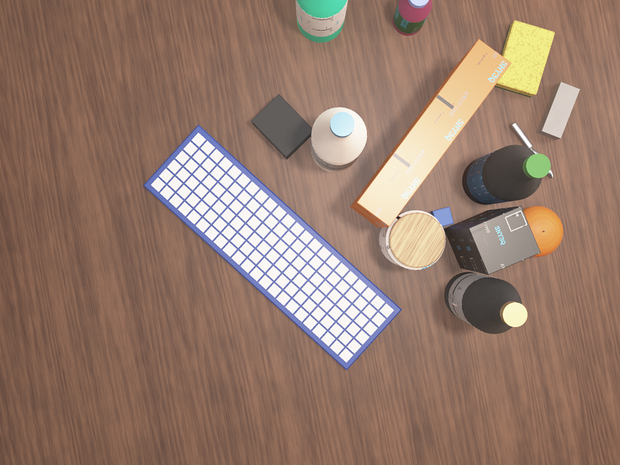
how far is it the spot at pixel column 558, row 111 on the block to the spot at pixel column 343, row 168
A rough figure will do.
approx. 35cm
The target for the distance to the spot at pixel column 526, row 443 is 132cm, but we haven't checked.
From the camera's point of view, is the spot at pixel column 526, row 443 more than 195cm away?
no
